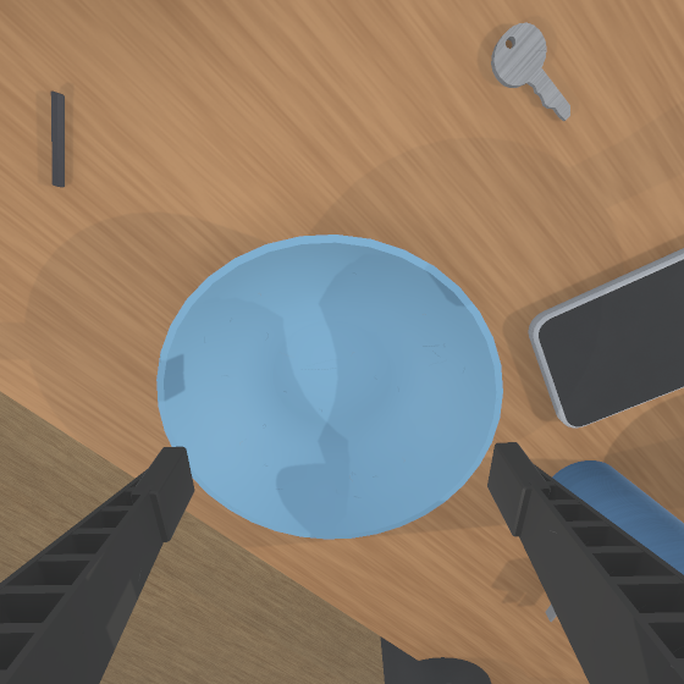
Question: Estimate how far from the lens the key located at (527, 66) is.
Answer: approximately 147 millimetres

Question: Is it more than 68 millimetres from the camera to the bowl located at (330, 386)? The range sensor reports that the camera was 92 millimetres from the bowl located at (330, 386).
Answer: yes

